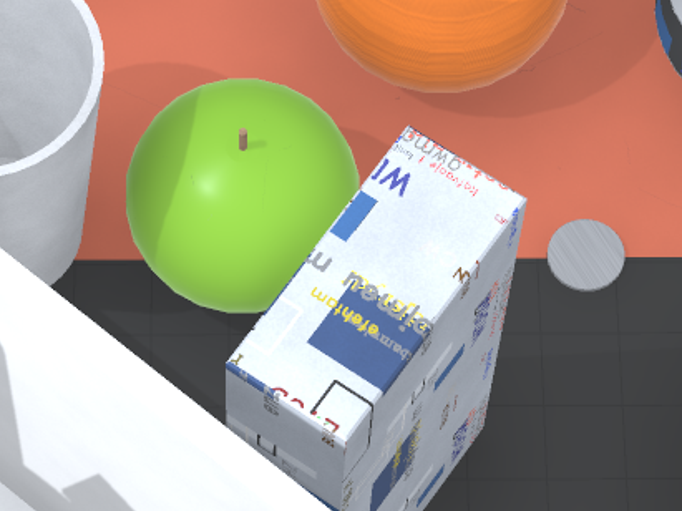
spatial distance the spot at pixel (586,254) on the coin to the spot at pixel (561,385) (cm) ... 5
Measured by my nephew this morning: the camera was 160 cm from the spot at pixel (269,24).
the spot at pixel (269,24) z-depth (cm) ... 160
